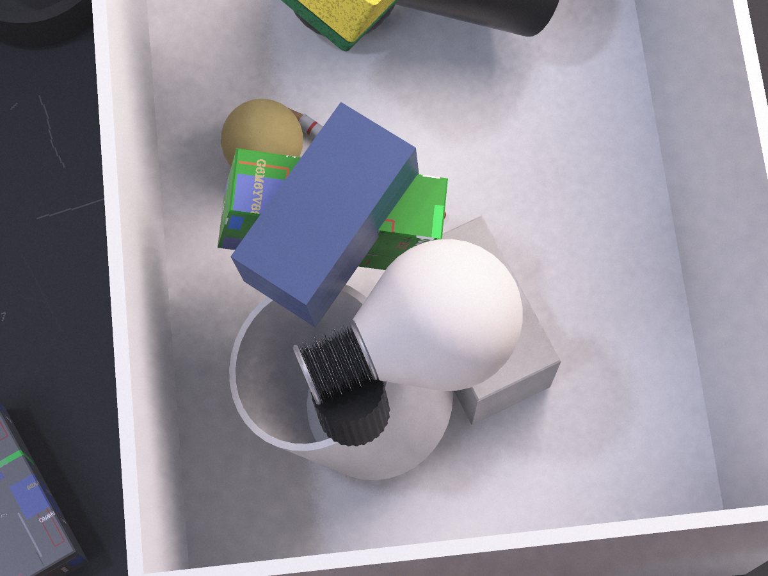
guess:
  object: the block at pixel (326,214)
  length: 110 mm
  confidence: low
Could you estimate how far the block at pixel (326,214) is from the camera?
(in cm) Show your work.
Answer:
True size ≈ 8.1 cm
Edge pixels: (269, 297), (385, 129)
Size in pixels = √((385 - 269)² + (297 - 129)²) = 204 px
Focal length ≈ 1620 px
Distance = focal length × true size / size in pixels = 1620 × 8.1 / 204 = 64.3 cm
